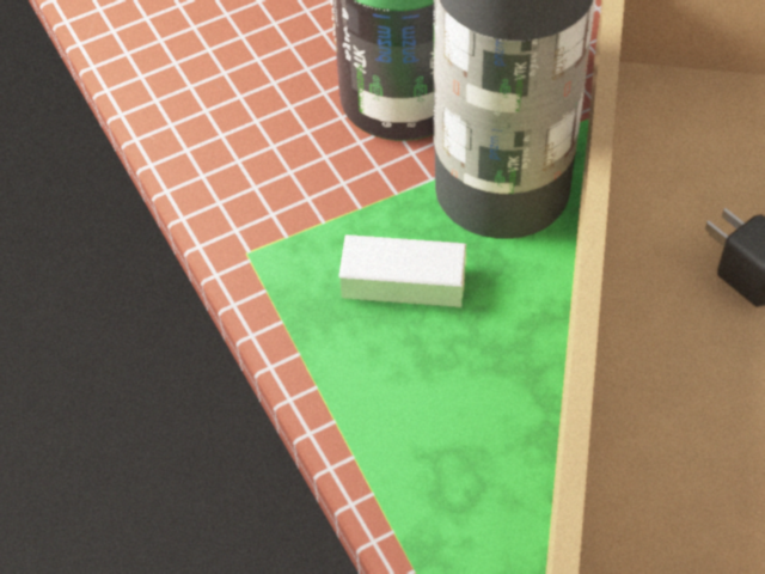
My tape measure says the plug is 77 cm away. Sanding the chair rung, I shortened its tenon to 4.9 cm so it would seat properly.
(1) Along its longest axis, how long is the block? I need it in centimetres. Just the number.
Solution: 6.9
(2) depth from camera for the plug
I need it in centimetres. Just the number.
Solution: 77
